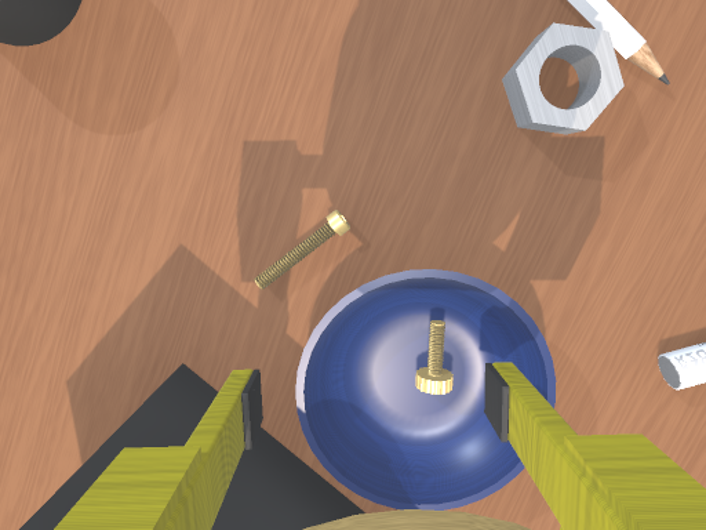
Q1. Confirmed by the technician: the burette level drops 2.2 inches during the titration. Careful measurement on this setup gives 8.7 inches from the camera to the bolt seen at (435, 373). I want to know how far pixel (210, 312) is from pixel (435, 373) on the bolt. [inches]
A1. ~4.4 inches

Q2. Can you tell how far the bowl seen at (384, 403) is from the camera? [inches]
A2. ~9.3 inches

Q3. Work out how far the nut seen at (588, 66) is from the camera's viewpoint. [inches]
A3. ~7.9 inches

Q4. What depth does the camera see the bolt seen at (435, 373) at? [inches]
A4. 8.7 inches

